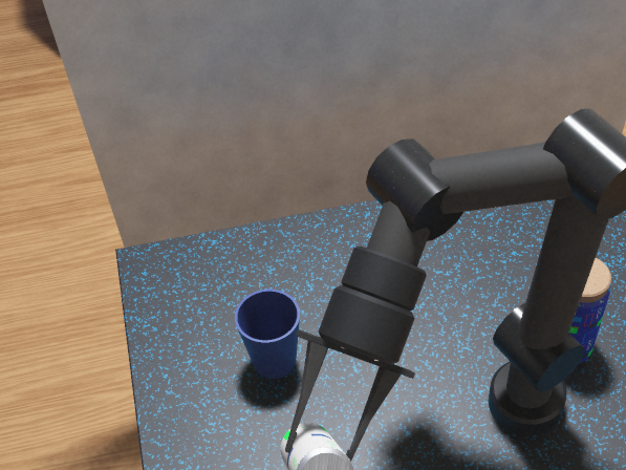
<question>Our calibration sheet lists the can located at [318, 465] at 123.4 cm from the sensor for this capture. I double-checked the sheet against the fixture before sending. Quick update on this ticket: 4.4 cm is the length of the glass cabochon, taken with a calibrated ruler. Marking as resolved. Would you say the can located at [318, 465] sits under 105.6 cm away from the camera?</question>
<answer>nope</answer>
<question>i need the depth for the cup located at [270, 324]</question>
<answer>about 171.9 cm</answer>
